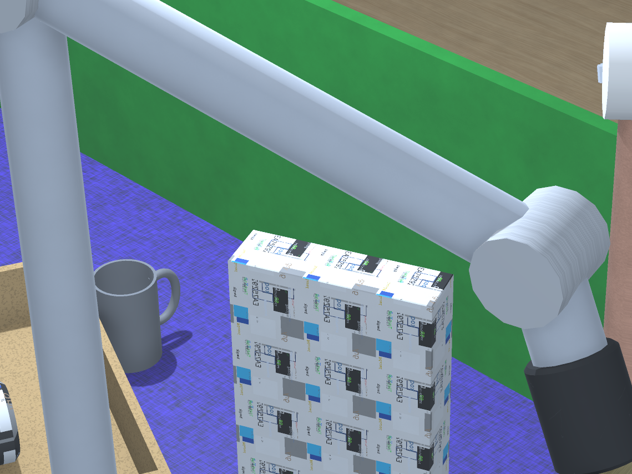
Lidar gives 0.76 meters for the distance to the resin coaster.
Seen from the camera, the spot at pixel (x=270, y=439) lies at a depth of 1.89 meters.
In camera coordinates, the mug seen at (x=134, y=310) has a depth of 2.1 meters.
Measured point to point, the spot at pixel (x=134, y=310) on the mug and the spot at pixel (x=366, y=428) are 0.37 meters apart.
